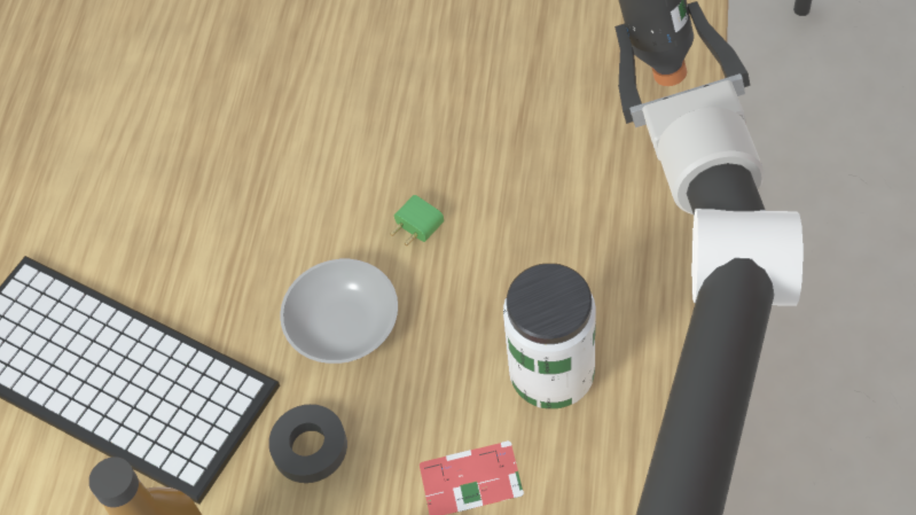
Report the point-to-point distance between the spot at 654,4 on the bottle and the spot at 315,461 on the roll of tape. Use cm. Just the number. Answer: 51.1
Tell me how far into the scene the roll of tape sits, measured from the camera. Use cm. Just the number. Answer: 129.4
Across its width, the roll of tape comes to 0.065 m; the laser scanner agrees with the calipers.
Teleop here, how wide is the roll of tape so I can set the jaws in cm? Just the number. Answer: 6.5
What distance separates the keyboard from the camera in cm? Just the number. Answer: 129.6
